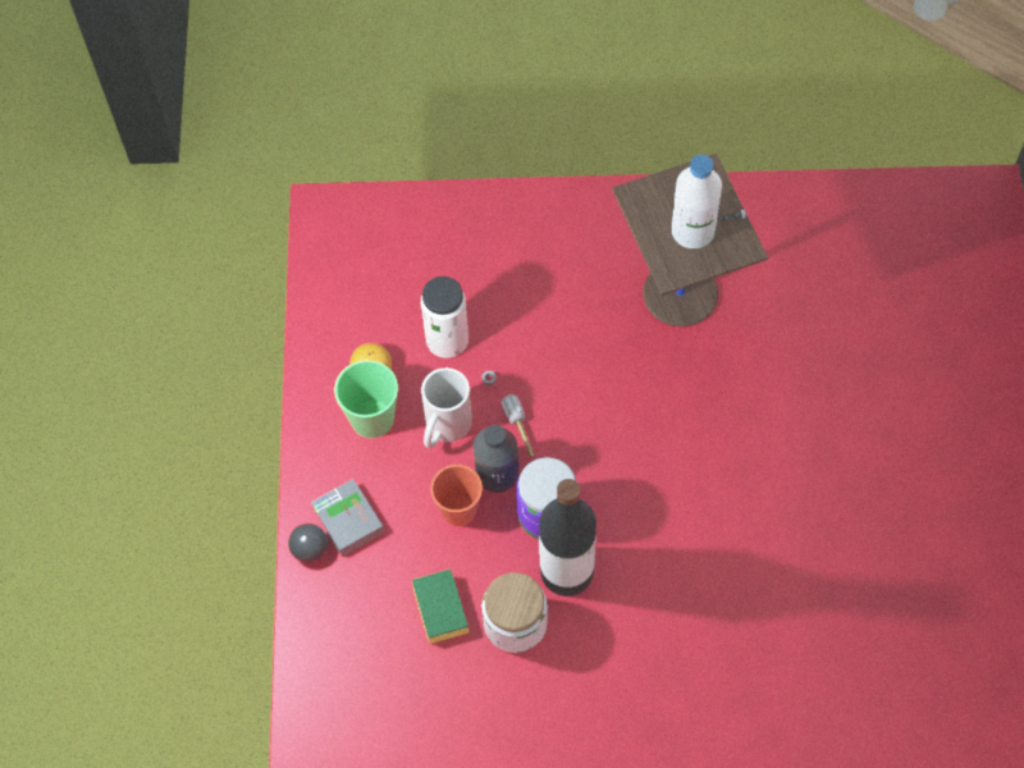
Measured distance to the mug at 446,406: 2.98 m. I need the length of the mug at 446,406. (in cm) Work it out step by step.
Depth ~ 298.0 cm (given)
Endpoints: (445, 368), (449, 440)
Apparent span = sqrt((449 - 445)**2 + (440 - 368)**2) = 72 px
Focal length ~ 1910 px
True span = depth * apparent span / focal length = 298.0 * 72 / 1910 = 11.2 cm
